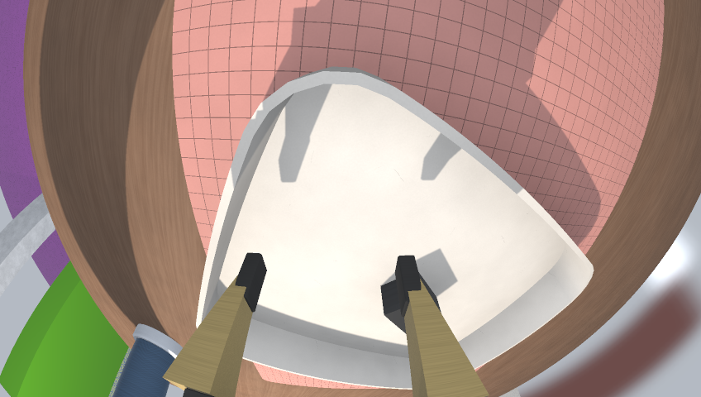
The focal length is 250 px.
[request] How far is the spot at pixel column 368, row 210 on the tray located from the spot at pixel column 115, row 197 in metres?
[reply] 0.194 m
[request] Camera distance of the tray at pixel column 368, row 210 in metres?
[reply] 0.14 m
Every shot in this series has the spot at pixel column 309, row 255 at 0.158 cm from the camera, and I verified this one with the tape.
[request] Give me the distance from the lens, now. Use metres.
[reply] It looks closer to 0.158 m, so I'd double-check that 0.158 cm.
